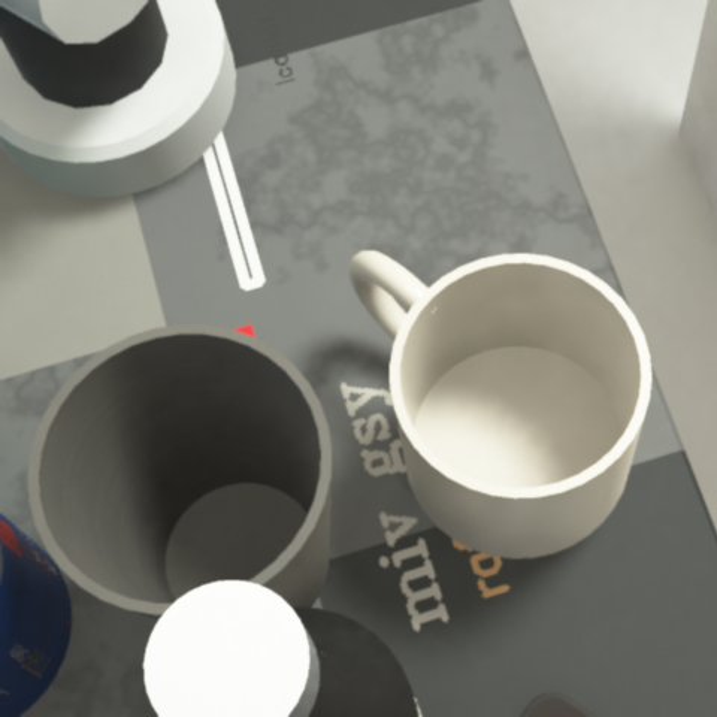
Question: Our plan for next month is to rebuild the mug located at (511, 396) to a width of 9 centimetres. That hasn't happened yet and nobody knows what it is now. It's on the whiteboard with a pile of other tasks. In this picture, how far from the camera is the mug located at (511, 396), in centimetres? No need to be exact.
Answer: 53 centimetres

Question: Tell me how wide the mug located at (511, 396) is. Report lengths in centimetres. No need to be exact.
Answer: 8 centimetres

